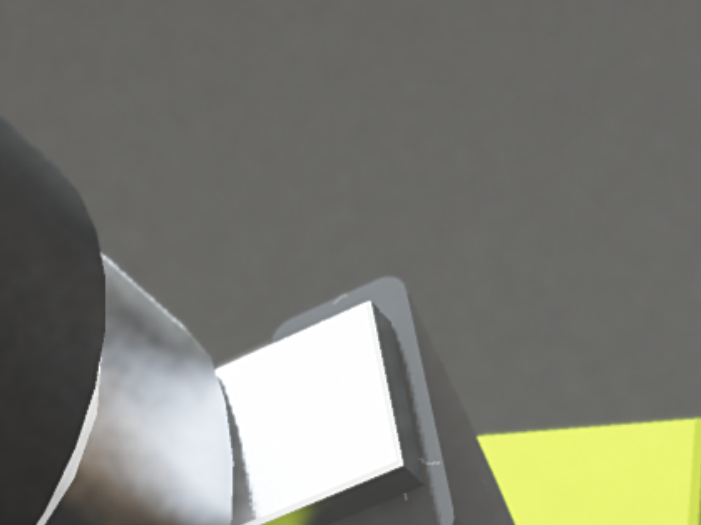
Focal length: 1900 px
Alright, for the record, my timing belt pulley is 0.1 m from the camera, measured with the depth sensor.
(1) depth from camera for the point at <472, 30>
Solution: 1.93 m
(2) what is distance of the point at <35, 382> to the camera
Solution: 0.17 m
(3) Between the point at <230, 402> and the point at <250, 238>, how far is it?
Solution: 1.63 m
